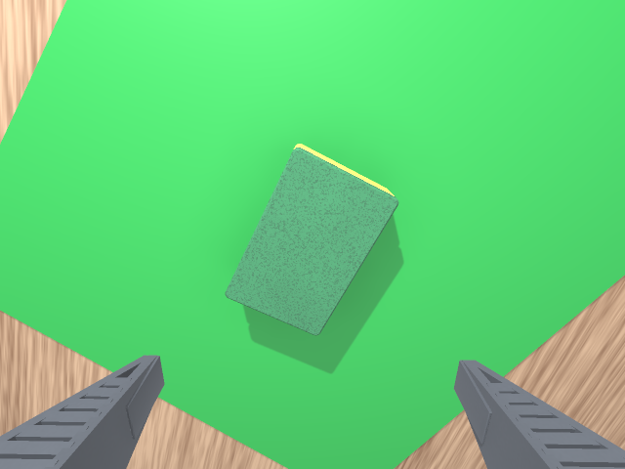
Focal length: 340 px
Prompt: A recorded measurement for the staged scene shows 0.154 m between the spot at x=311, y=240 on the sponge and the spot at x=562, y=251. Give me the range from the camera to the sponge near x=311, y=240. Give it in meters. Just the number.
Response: 0.176

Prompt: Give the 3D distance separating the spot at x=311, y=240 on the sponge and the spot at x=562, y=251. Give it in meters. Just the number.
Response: 0.154

